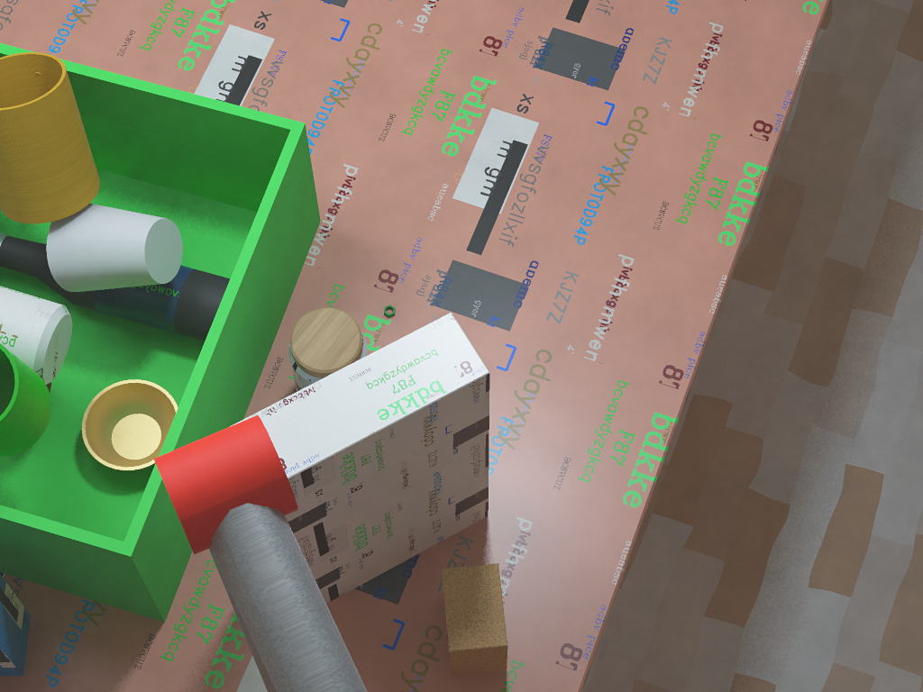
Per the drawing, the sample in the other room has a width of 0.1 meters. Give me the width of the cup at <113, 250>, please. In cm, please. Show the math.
Distance from the camera ≈ 158.7 cm
Opposite edges: (110, 207), (118, 288)
Apparent span = √((118 - 110)² + (288 - 207)²) = 81 px
Focal length ≈ 1890 px
Real span = distance from the camera · apparent span / focal length = 158.7 · 81 / 1890 = 6.8 cm
